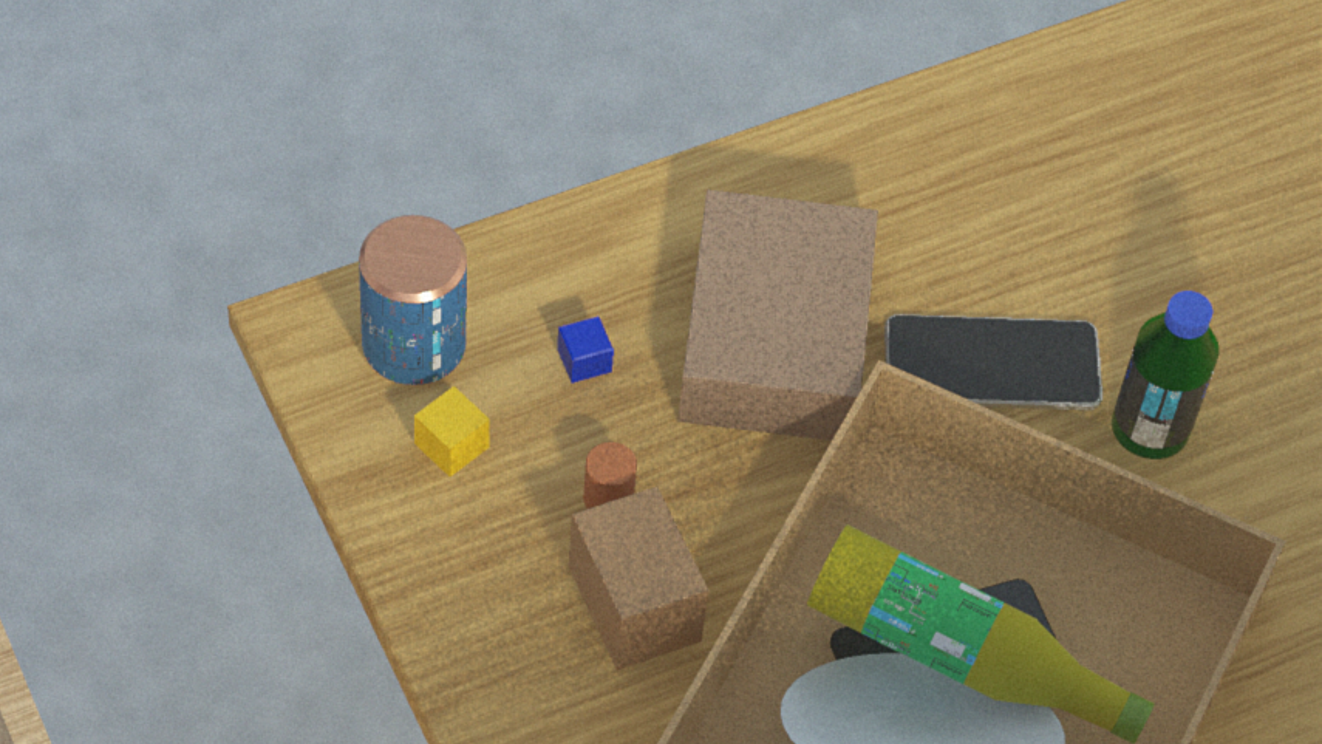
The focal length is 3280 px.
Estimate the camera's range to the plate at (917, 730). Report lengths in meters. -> 2.15 m
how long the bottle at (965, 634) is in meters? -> 0.23 m
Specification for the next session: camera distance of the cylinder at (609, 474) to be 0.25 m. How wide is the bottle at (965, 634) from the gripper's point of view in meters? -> 0.06 m
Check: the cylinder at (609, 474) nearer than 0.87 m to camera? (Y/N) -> N
